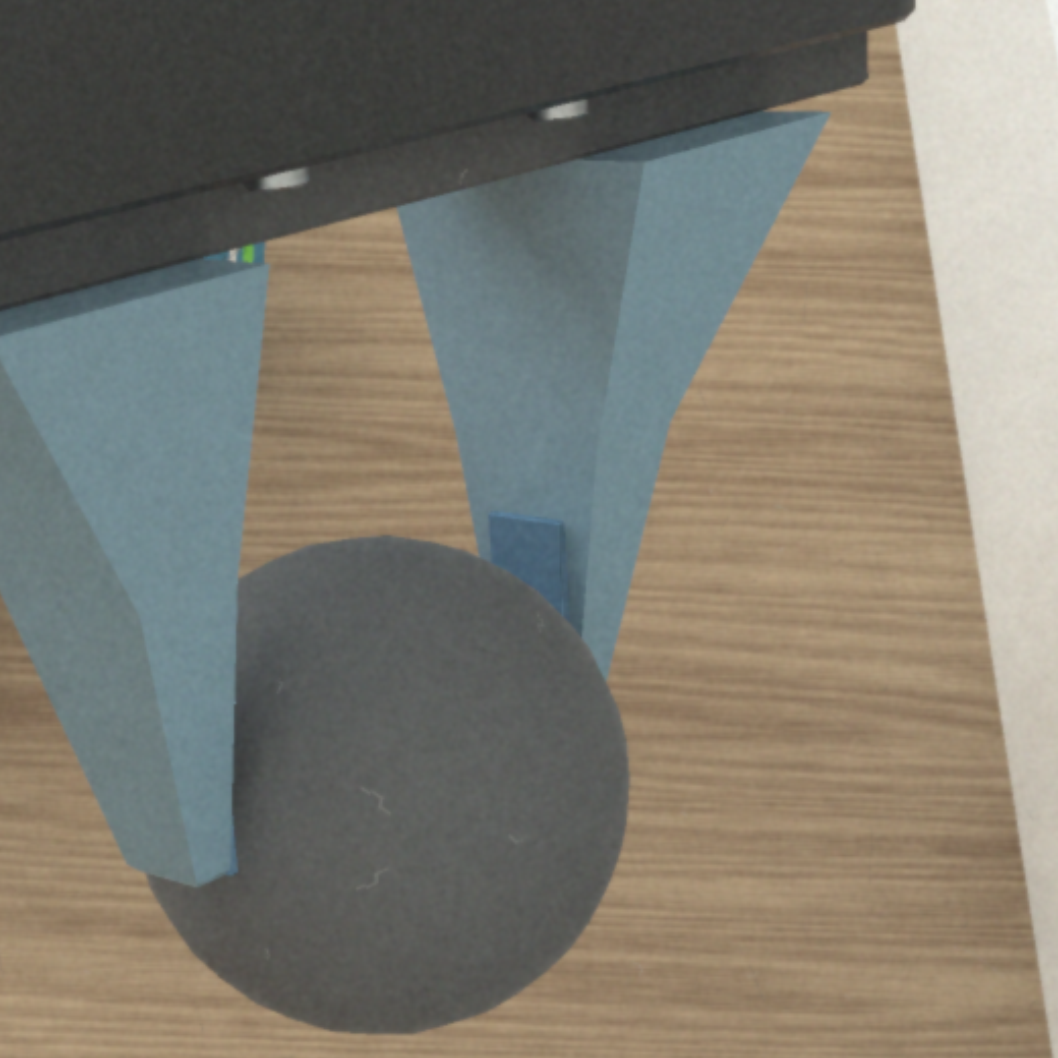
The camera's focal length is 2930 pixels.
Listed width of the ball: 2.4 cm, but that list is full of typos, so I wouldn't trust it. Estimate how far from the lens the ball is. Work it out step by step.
True size ≈ 3.5 cm
Endpoints: (235, 739), (617, 860)
Size in pixels = sqrt((617 - 235)^2 + (860 - 739)^2) = 401 px
Depth = focal length * true size / size in pixels = 2930 * 3.5 / 401 = 25.6 cm
